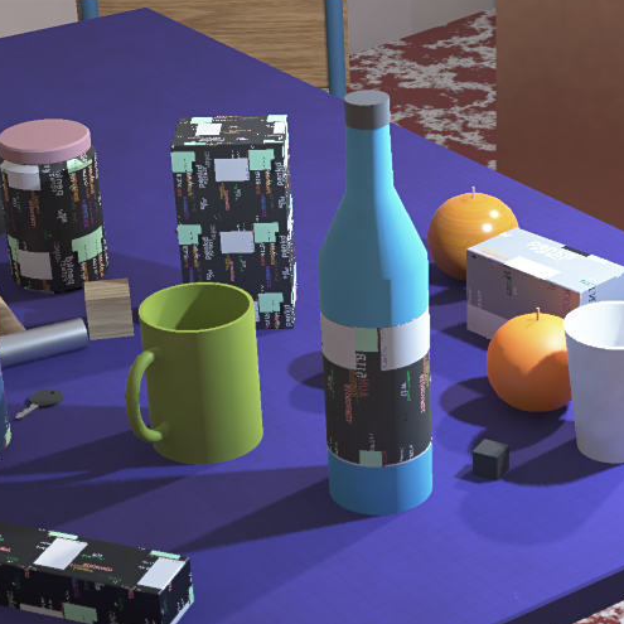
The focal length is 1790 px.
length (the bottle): 0.31 m.
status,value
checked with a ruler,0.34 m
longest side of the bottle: 0.34 m.
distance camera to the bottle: 1.36 m.
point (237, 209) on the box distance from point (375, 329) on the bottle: 0.37 m.
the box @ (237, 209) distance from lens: 1.68 m.
